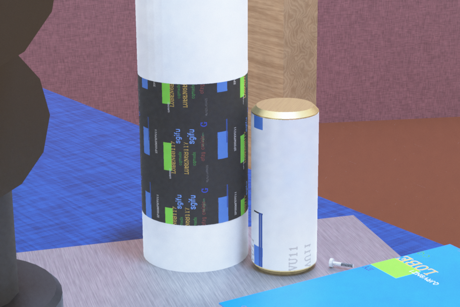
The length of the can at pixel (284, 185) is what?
14 centimeters

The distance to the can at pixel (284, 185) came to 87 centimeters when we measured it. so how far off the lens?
87 centimeters

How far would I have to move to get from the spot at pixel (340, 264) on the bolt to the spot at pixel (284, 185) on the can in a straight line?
8.8 centimeters

